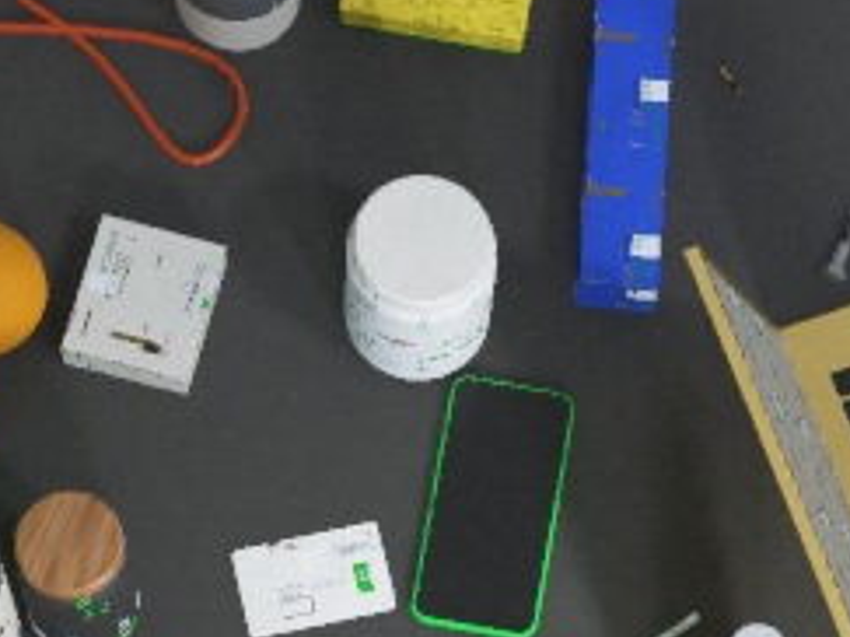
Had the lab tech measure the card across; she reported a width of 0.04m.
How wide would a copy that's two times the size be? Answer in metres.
Going by the figure you gave, it's 0.08m.

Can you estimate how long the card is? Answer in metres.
0.07m end to end.

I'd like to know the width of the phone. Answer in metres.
0.06m wide.

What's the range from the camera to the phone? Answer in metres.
The depth is 1.52m.

